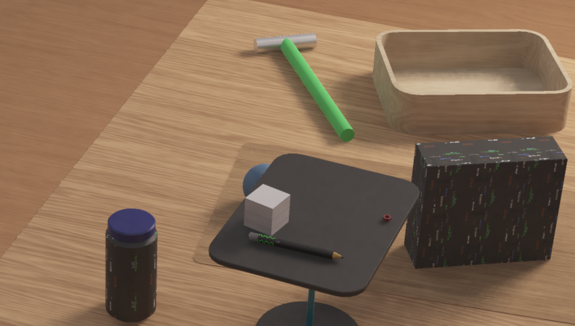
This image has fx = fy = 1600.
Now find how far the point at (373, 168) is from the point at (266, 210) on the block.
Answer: 1.8 ft
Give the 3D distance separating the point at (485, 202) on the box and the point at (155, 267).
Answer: 1.6 ft
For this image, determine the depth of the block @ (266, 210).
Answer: 6.5 ft
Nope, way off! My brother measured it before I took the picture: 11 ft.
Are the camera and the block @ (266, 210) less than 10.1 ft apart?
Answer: no
